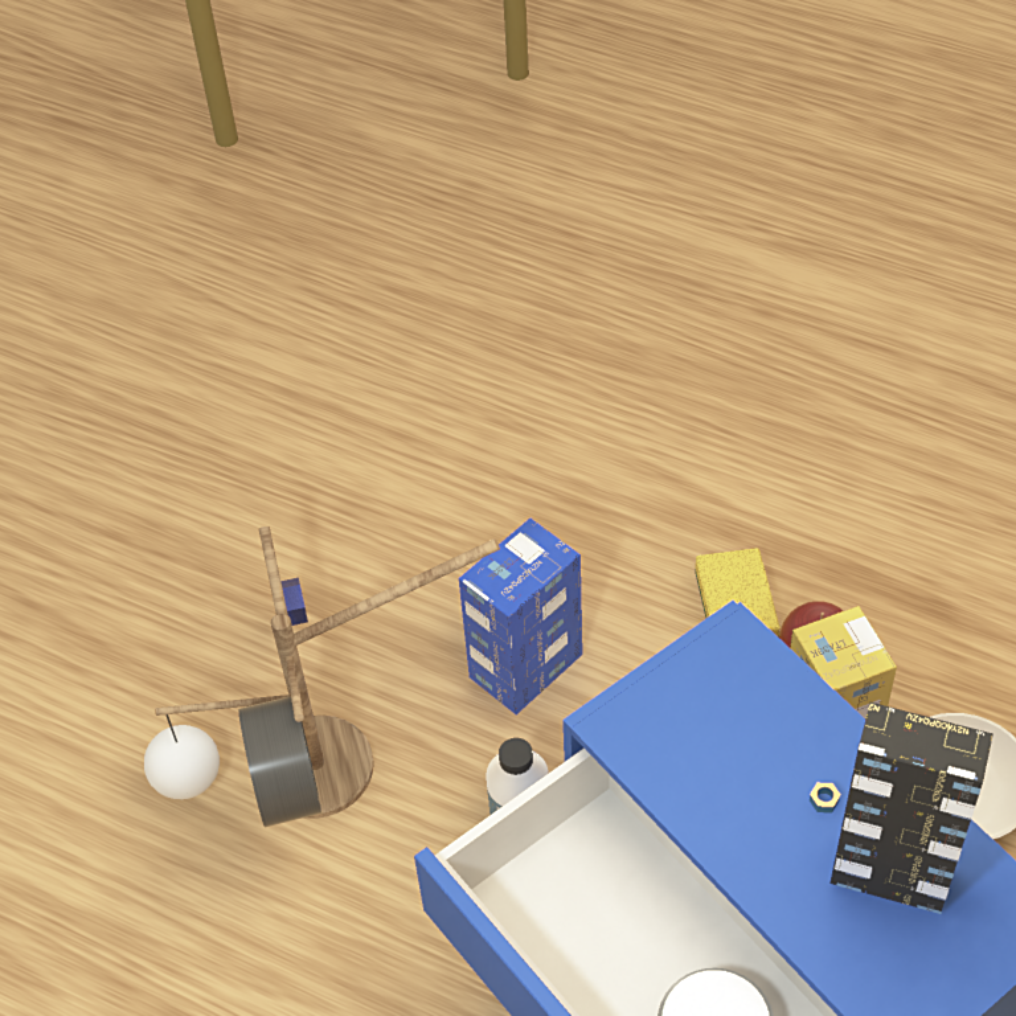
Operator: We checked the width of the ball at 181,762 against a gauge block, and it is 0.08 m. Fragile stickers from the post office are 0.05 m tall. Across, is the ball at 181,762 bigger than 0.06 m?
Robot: yes
